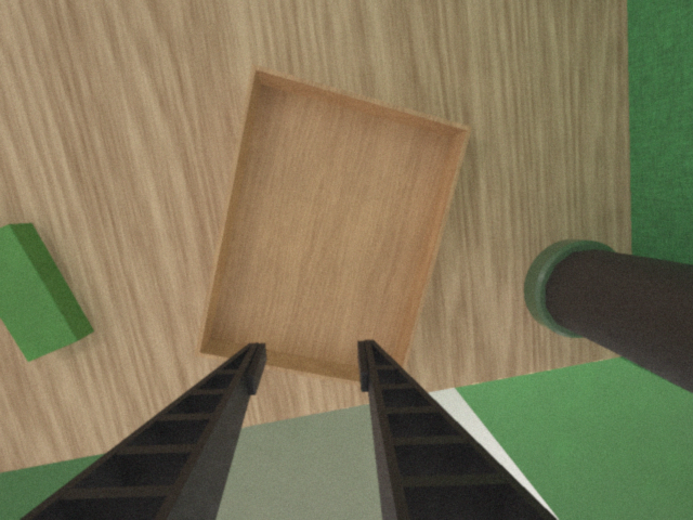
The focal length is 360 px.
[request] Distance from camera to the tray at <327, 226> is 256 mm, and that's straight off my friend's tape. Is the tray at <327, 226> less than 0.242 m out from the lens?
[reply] no
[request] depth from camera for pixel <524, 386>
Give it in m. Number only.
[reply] 0.98
